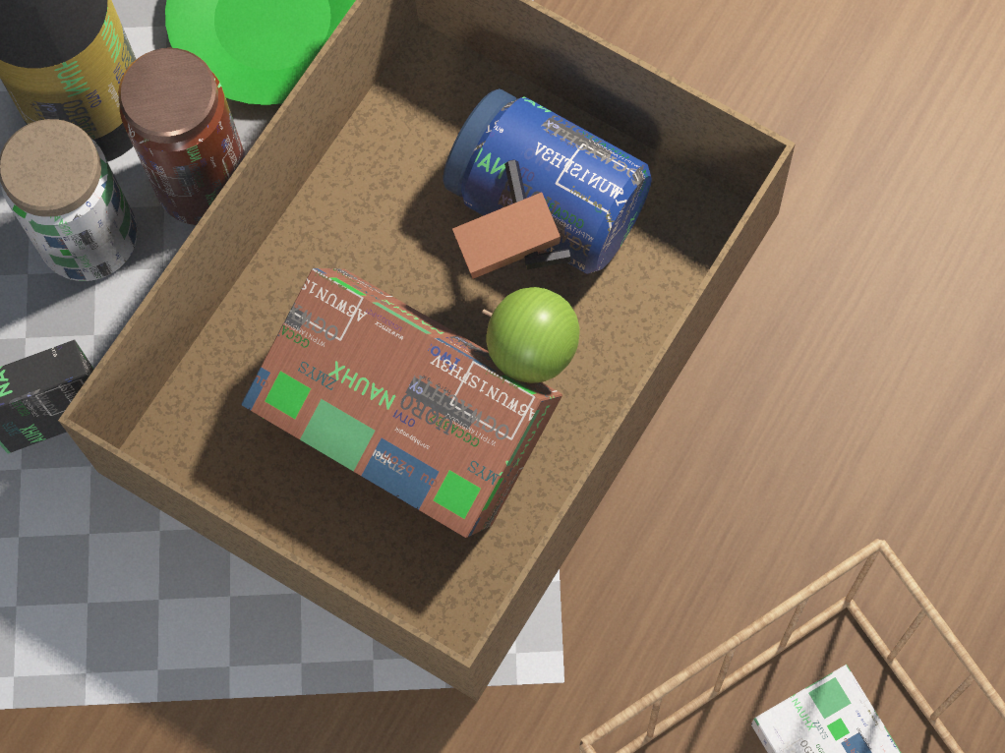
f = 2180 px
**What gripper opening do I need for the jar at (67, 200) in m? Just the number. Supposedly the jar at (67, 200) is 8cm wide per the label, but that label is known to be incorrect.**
0.07

